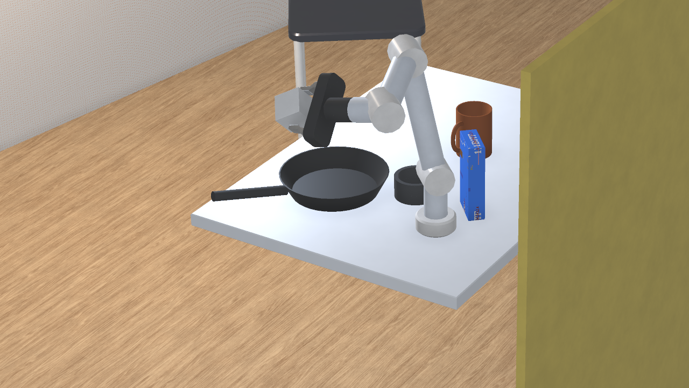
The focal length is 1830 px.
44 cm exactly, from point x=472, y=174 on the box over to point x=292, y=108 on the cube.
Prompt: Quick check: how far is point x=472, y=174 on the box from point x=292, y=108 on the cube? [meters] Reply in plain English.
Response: A straight line from point x=472, y=174 on the box to point x=292, y=108 on the cube would be 0.44 m long.

